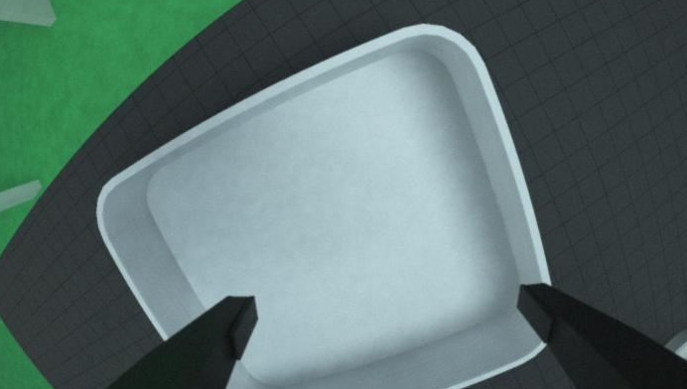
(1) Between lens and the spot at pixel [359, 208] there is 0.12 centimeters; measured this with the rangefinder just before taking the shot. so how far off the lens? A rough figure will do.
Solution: About 25 centimeters, going by the photo. Is 0.12 centimeters a typo?
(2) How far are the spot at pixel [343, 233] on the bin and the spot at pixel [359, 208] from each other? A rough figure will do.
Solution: Around 2 centimeters.
